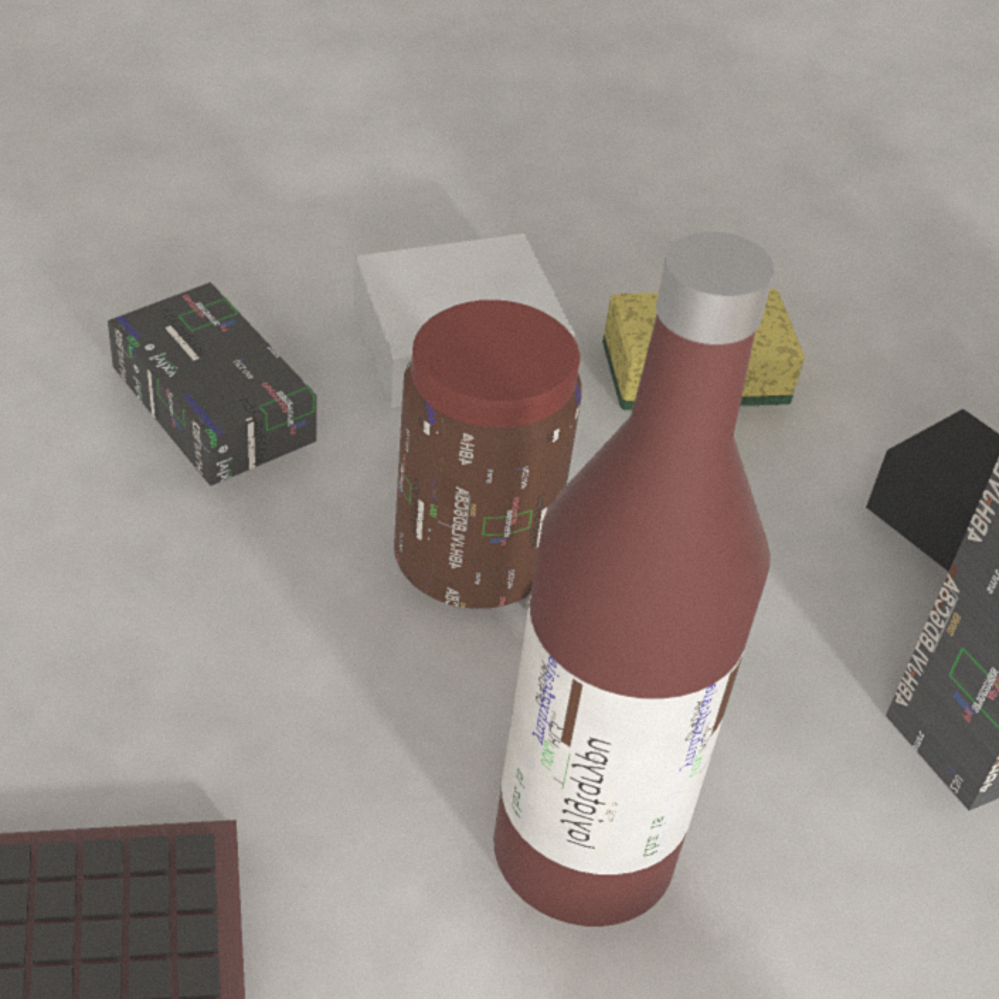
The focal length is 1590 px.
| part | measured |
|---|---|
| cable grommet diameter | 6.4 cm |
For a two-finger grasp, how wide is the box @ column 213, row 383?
I'd put it at 7.1 cm.
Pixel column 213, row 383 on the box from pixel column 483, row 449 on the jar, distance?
They're about 19.5 cm apart.
